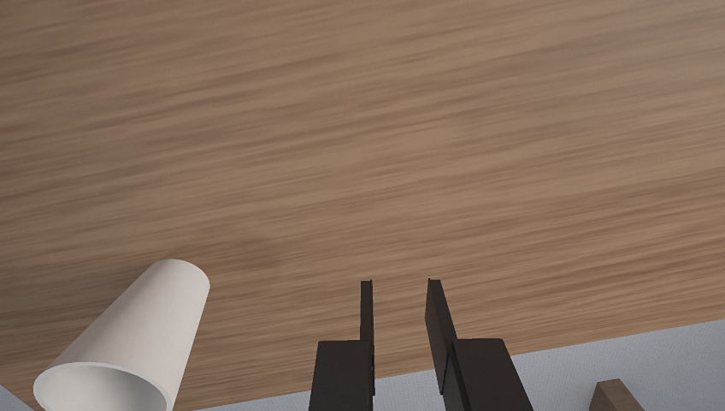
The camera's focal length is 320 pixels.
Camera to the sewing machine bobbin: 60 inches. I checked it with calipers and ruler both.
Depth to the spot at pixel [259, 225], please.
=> 9.1 inches
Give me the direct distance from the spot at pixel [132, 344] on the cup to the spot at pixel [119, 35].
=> 6.4 inches
